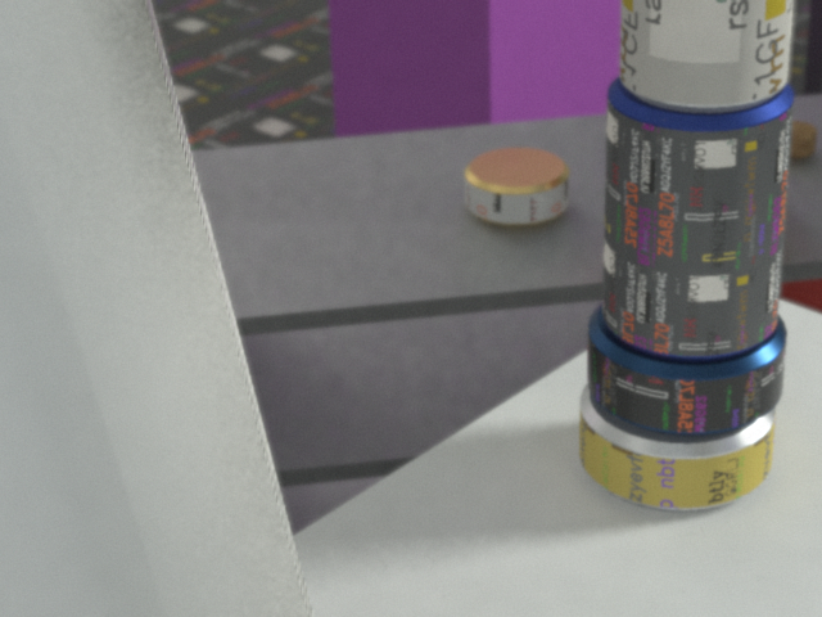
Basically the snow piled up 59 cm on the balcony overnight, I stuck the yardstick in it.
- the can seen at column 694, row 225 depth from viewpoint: 72 cm
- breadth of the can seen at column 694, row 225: 7 cm
